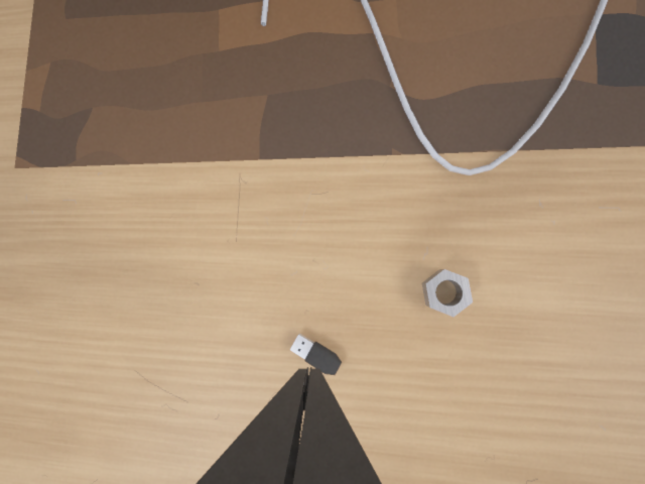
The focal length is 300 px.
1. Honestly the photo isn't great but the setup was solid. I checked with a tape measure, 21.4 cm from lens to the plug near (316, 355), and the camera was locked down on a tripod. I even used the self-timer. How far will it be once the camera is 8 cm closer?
That comes to 13.4 cm.
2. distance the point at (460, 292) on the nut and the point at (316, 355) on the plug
I get 10.8 cm.
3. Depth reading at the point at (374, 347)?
That's 21.9 cm.
